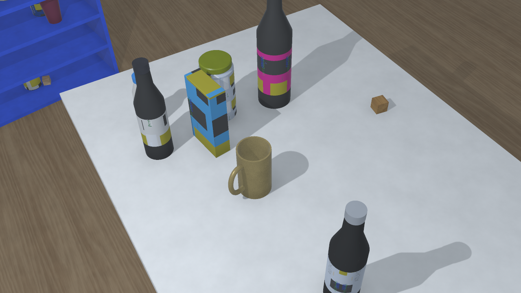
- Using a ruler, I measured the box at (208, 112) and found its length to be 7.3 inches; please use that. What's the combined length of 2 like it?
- 14.6 inches
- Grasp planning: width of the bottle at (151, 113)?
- 2.3 inches
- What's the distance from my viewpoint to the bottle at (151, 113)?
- 40 inches
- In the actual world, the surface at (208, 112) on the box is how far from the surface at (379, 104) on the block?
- 15.7 inches
